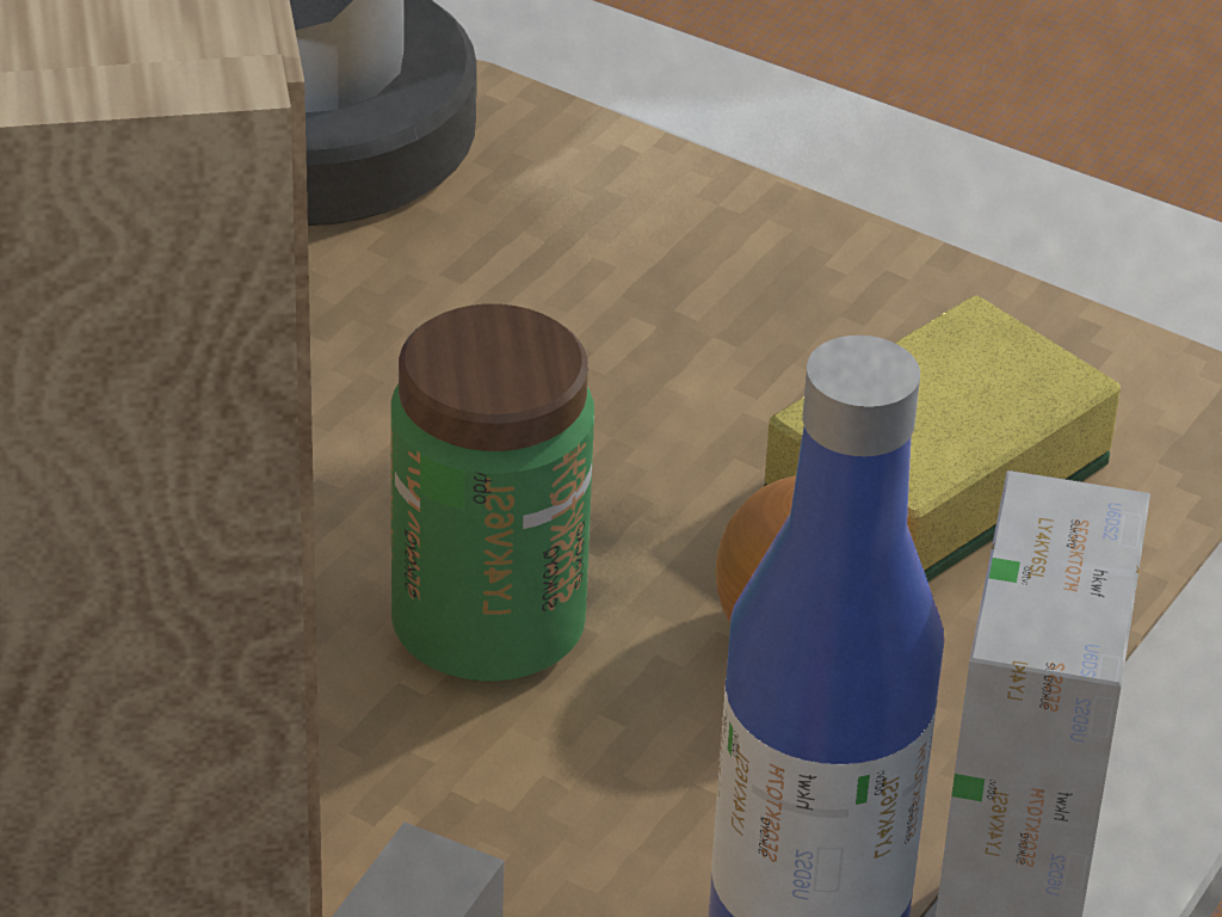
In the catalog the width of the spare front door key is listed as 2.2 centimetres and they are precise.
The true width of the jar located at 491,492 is 6 centimetres.
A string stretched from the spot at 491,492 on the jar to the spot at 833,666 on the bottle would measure 18 centimetres.
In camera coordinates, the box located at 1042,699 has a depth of 100 centimetres.
